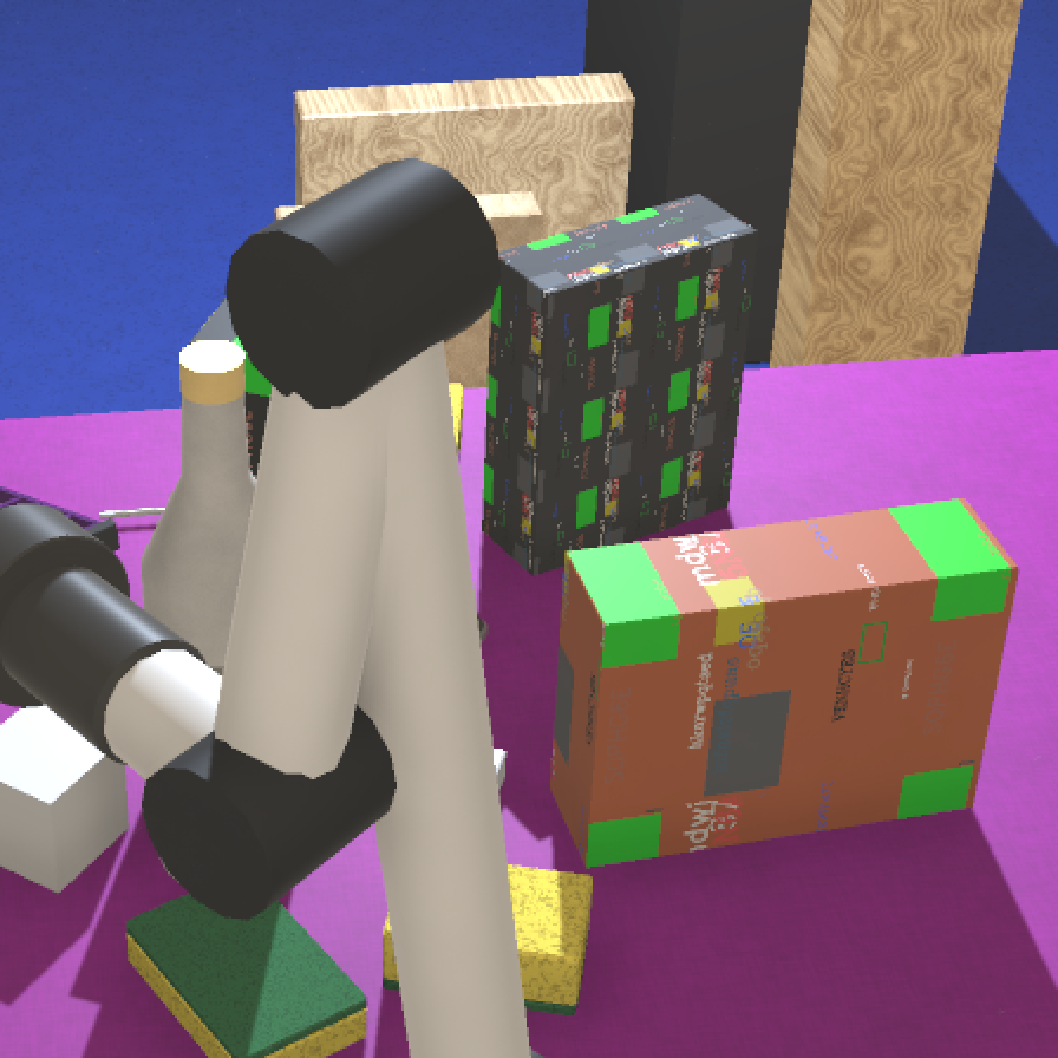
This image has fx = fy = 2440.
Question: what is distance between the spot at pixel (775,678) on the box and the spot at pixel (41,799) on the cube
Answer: 37.5 cm

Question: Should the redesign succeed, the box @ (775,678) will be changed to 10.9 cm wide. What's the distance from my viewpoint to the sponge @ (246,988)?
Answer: 117.4 cm

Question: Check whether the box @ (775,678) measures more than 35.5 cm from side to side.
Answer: no

